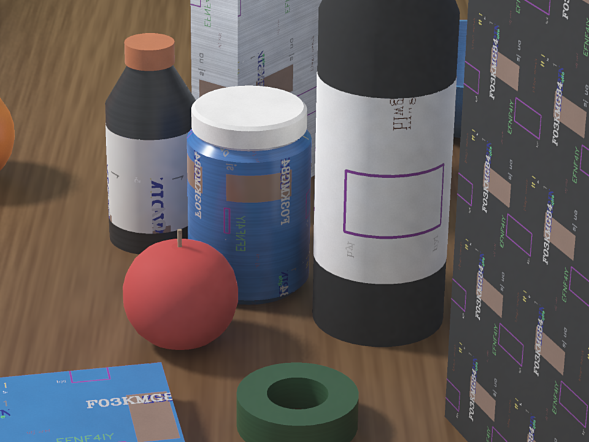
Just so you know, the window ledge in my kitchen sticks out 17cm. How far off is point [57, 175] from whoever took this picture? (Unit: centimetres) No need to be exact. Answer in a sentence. Point [57, 175] sits 123cm from the camera.
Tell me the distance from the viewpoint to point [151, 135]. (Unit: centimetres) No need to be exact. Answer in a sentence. Point [151, 135] is at a depth of 109cm.
